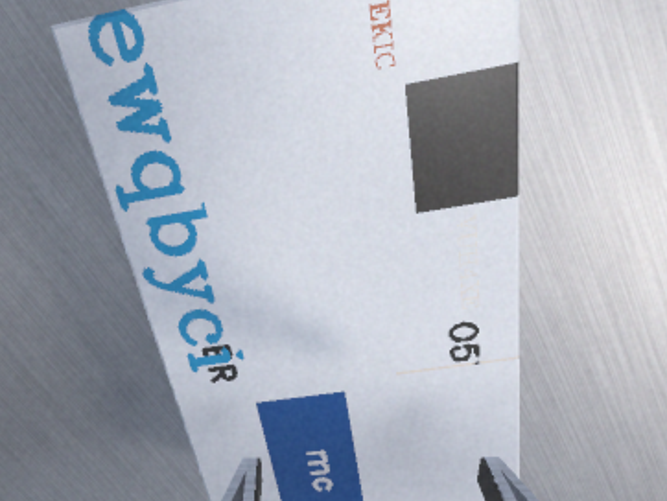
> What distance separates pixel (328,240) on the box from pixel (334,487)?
Around 7 centimeters.
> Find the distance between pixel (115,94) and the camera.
It's about 10.3 centimeters away.
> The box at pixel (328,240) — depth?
That's 11.6 centimeters.
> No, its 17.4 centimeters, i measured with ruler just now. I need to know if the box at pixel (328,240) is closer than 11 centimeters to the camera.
no
